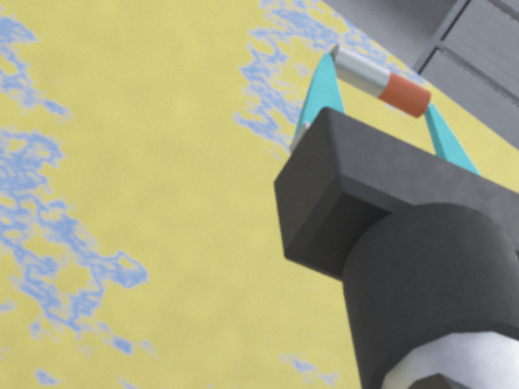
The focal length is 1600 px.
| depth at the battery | 72.5 centimeters |
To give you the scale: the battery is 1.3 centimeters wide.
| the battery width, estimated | 1.3 centimeters |
